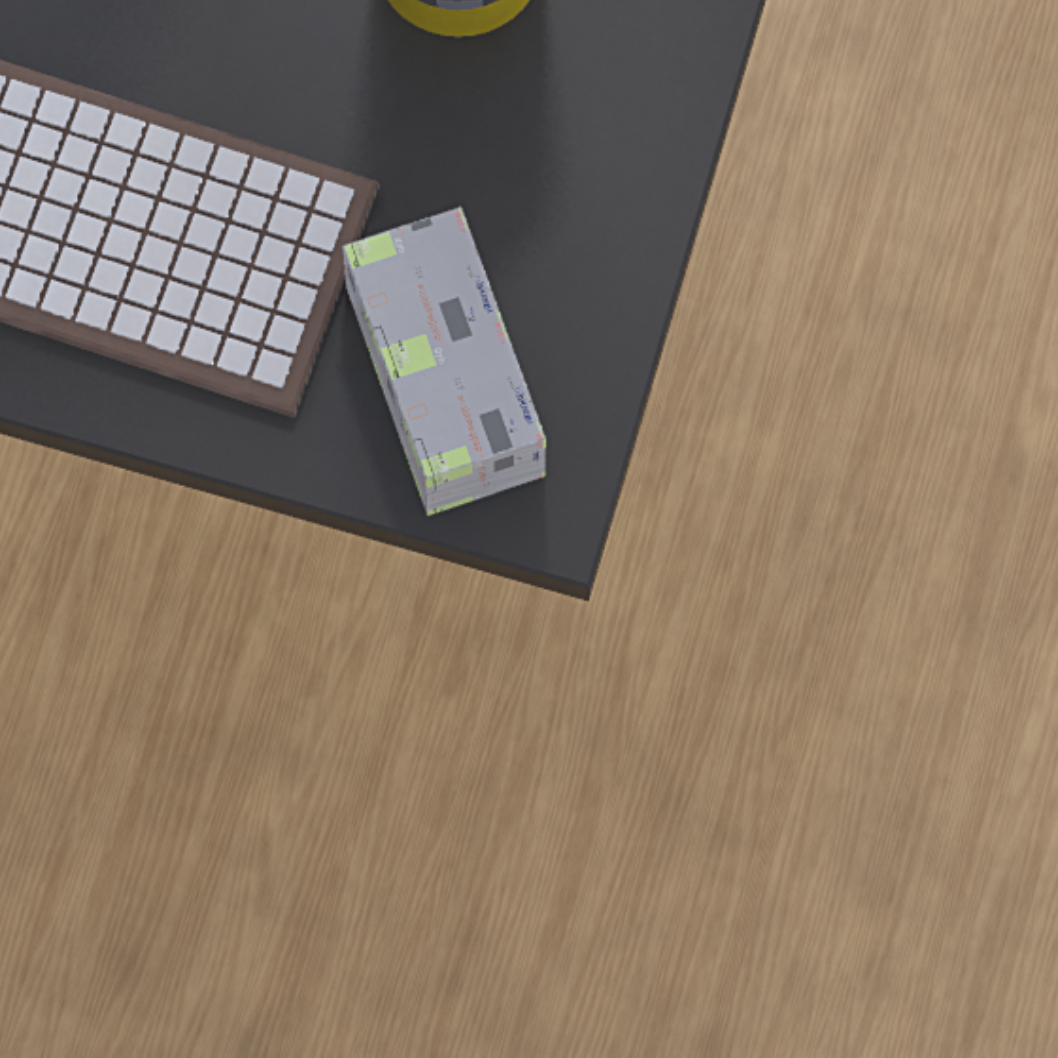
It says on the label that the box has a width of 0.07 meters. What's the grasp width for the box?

0.07 meters

